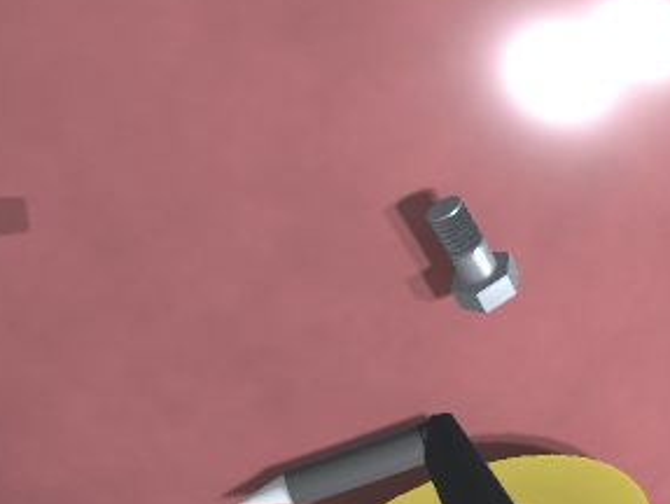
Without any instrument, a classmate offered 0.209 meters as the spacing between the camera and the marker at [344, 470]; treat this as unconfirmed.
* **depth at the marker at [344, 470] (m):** 0.28
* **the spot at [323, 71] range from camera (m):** 0.231
